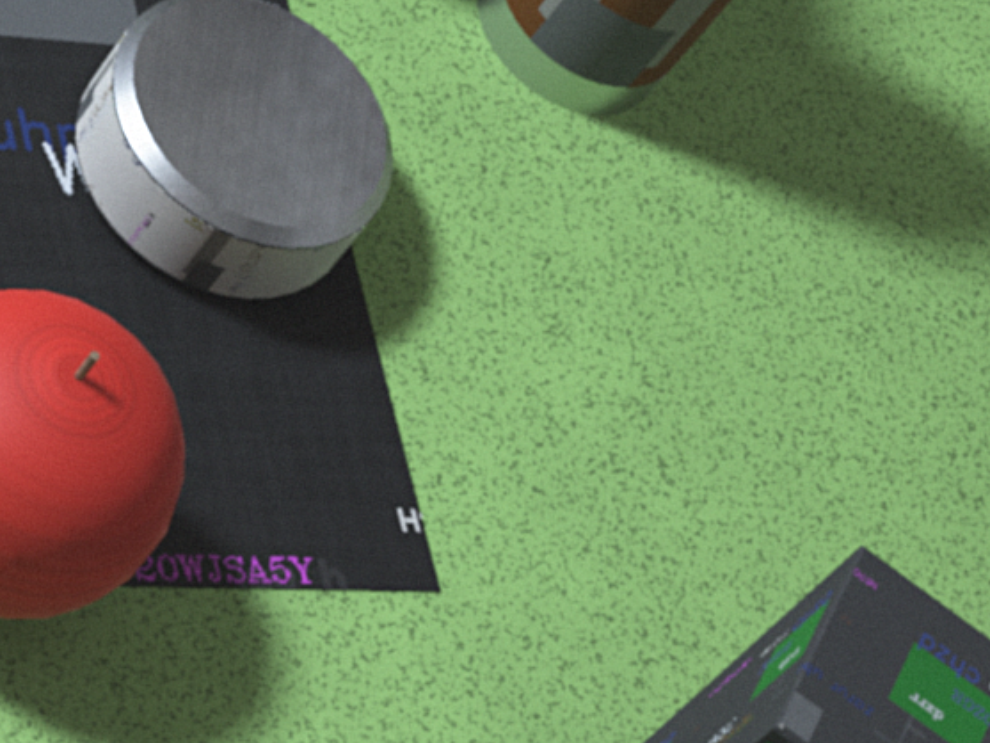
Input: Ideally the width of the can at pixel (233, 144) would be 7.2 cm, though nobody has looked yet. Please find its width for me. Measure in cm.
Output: 8.3
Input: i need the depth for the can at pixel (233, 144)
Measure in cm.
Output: 113.8
